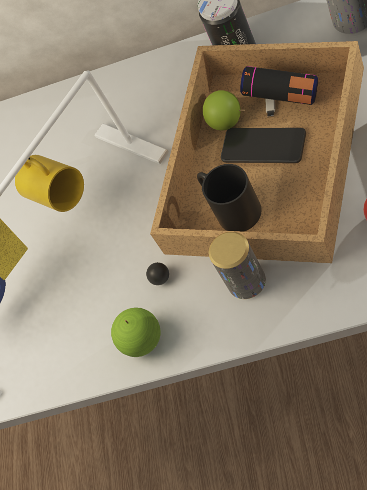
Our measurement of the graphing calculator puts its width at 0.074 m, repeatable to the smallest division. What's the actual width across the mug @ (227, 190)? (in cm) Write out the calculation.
Depth ≈ 163.8 cm
Opposite edges: (210, 207), (252, 187)
Size in pixels = √((252 − 210)² + (207 − 187)²) = 47 px
Focal length ≈ 980 px
Real size = depth × size in pixels ÷ focal length = 163.8 × 47 ÷ 980 = 7.9 cm
